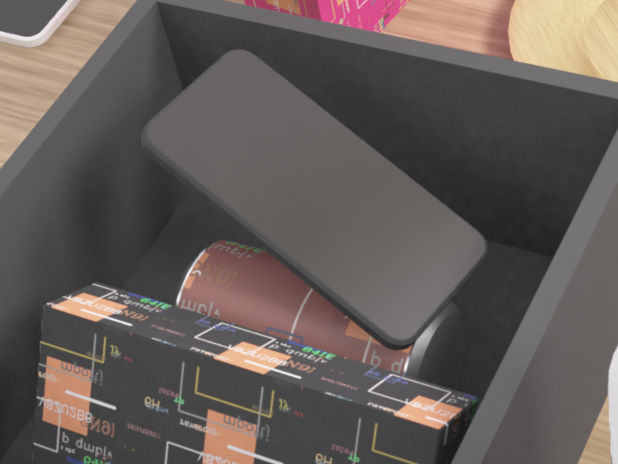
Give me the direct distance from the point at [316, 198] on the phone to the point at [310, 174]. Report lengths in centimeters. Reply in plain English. The direct distance between the point at [316, 198] on the phone and the point at [310, 174] works out to 1.2 cm.
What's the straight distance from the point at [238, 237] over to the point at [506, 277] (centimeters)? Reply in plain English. Taking depth into account, the point at [238, 237] and the point at [506, 277] are 14.2 cm apart.
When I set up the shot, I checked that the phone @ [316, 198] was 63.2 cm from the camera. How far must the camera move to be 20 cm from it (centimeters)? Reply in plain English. It works out to 43.2 cm.
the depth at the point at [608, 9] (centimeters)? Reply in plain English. The camera depth at the point at [608, 9] is 82 cm.
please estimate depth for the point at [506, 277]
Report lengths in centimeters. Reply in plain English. The z-distance from the camera to the point at [506, 277] is 71.2 cm.
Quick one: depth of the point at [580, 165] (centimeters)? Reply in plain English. The point at [580, 165] sits 66.2 cm from the camera.
